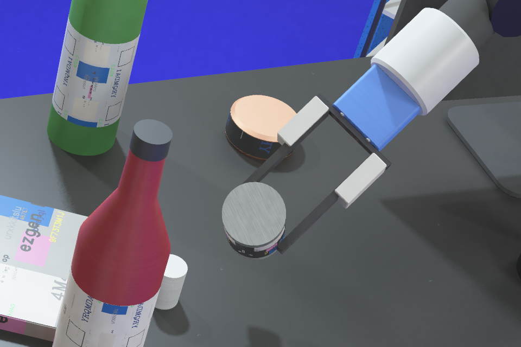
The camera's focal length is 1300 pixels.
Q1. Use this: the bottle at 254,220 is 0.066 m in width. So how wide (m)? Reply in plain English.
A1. The bottle at 254,220 has a width of 0.066 m.

